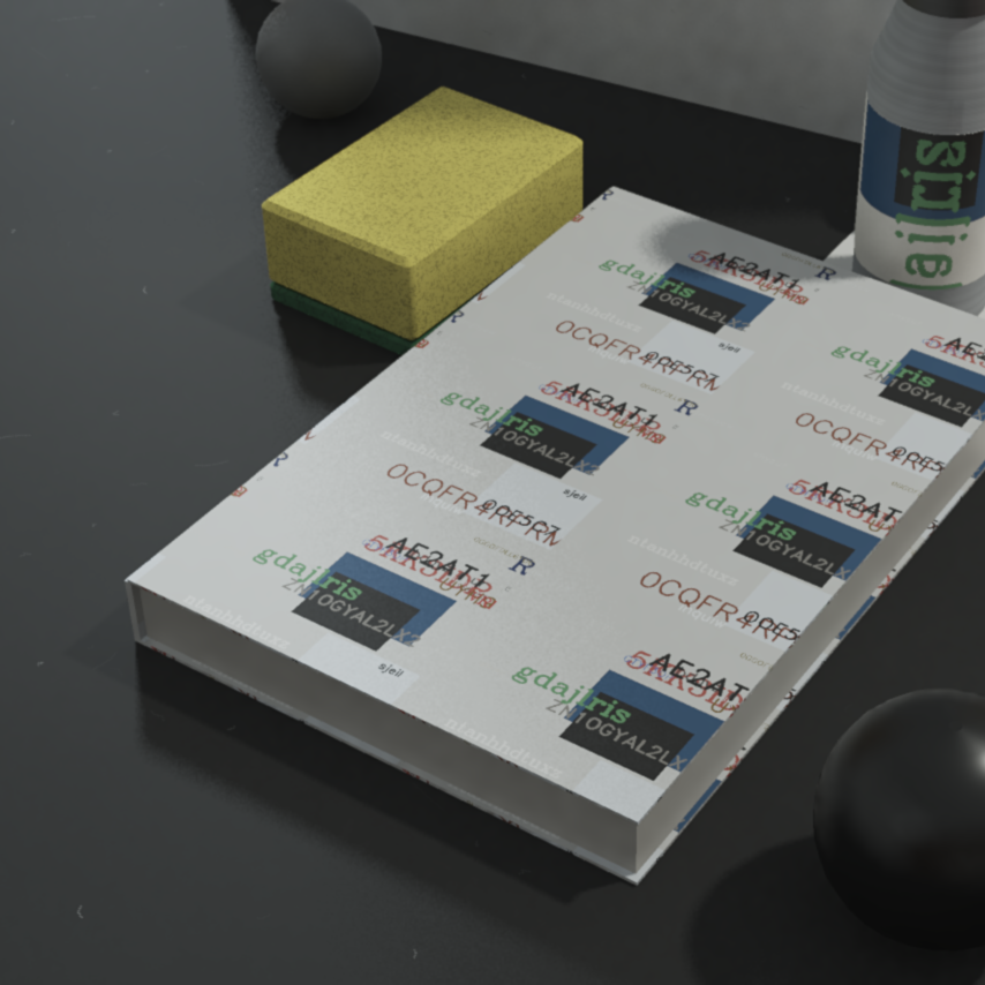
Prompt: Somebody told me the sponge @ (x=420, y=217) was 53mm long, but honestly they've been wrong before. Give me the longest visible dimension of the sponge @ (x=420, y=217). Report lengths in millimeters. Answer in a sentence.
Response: I'd say 93mm.

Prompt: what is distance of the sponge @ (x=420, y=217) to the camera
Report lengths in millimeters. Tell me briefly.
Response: 676mm.

